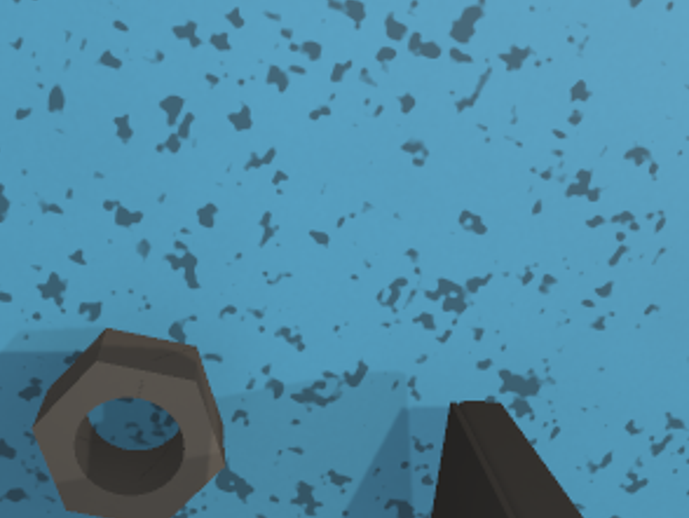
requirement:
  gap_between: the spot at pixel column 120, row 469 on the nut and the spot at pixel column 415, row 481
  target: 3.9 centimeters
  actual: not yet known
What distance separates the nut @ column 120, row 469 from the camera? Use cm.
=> The z-distance from the camera to the nut @ column 120, row 469 is 9.6 centimeters.
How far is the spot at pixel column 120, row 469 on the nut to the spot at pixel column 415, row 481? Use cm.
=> A straight line from the spot at pixel column 120, row 469 on the nut to the spot at pixel column 415, row 481 would be 3.8 centimeters long.
